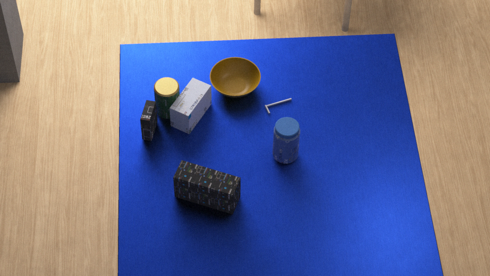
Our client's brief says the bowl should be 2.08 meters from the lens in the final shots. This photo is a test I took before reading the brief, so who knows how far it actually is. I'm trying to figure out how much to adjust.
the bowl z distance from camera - 3.24 meters
